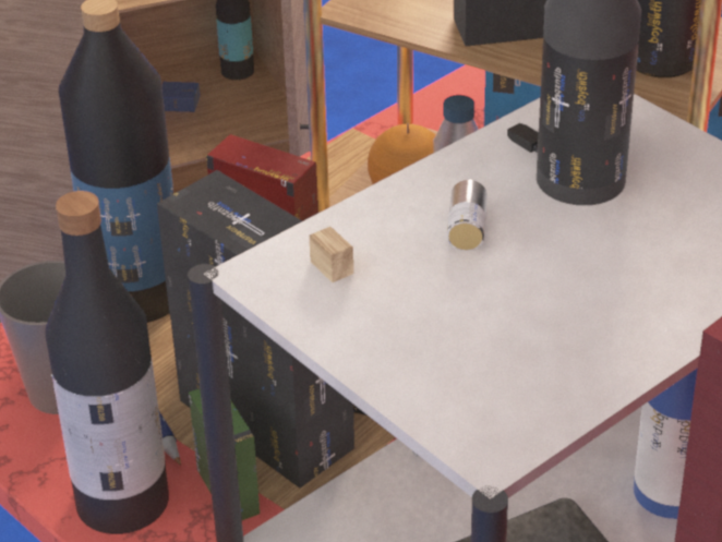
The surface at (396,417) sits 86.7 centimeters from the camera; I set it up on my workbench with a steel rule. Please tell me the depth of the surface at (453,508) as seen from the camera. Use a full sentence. The distance from the camera to the surface at (453,508) is 112.7 centimeters.
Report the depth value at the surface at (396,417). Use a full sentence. Seen from the camera, the surface at (396,417) lies at a depth of 86.7 centimeters.
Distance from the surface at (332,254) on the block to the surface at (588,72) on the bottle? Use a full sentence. The 3D distance between the surface at (588,72) on the bottle and the surface at (332,254) on the block comes to 17.9 centimeters.
